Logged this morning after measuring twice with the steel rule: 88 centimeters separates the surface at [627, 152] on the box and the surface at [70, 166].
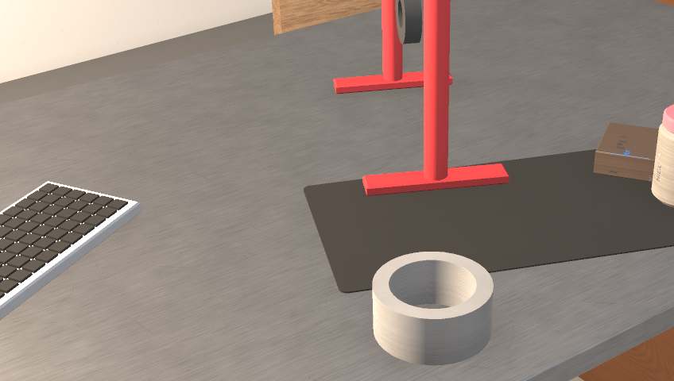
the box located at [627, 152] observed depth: 153 centimeters
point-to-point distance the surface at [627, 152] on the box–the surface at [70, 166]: 88 centimeters
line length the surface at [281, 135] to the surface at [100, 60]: 377 centimeters
